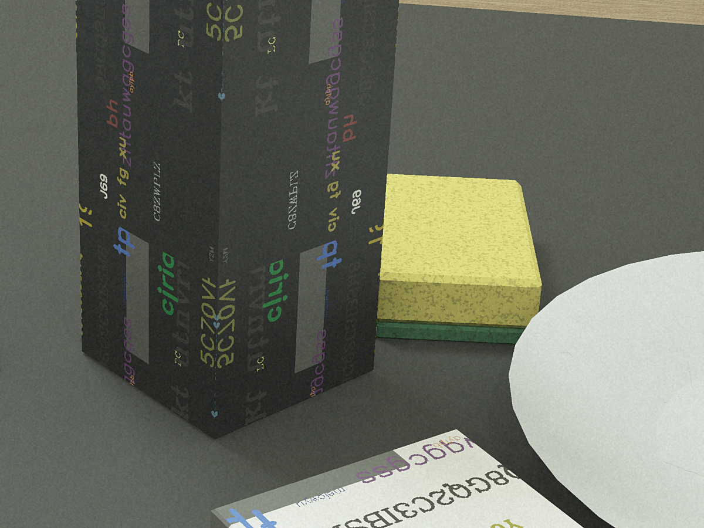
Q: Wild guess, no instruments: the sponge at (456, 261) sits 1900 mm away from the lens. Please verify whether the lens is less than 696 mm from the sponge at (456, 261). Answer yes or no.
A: Yes.
